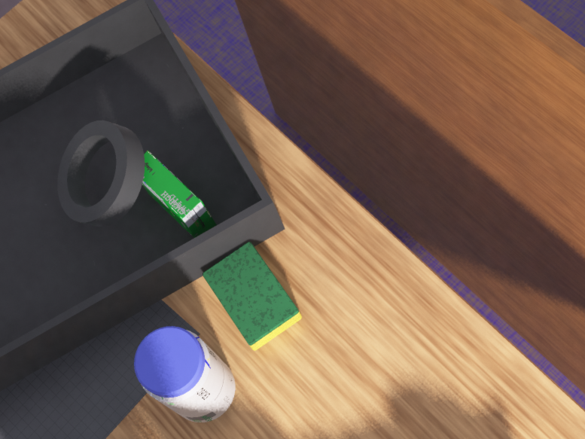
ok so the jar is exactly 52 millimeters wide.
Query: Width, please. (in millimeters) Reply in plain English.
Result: 52 millimeters
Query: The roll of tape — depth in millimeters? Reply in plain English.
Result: The depth is 765 millimeters.
